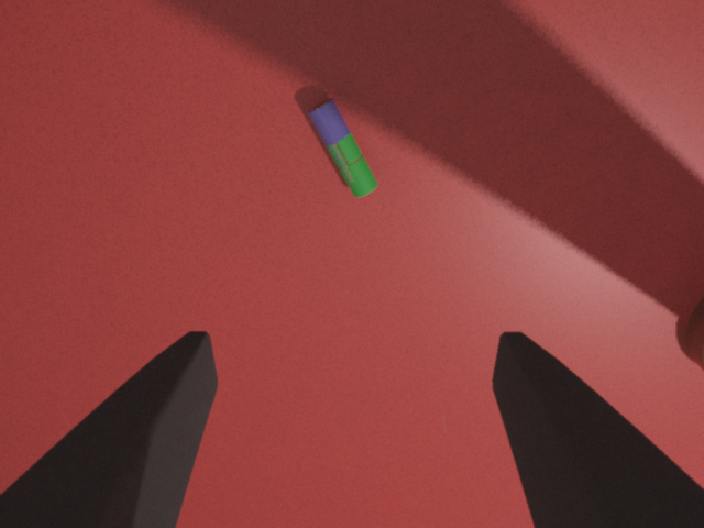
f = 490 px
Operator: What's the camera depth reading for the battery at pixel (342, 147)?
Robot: 24.2cm
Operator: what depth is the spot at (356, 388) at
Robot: 33.3cm
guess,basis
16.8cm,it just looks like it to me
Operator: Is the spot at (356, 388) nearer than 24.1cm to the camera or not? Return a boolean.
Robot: false
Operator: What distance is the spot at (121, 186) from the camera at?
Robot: 26.6cm
